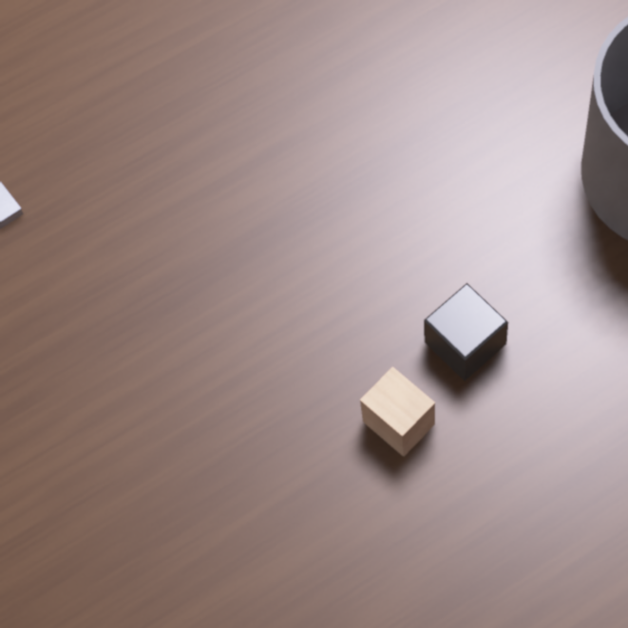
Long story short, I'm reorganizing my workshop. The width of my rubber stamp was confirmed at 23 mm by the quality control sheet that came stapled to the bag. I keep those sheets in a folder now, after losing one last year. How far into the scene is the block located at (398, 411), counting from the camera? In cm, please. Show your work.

True span ≈ 3.3 cm
Edge pixels: (372, 389), (424, 434)
Span in the image = √((424 − 372)² + (434 − 389)²) = 69 px
Focal length ≈ 1780 px
Depth = focal length × true span ÷ span in the image = 1780 × 3.3 ÷ 69 = 85.1 cm
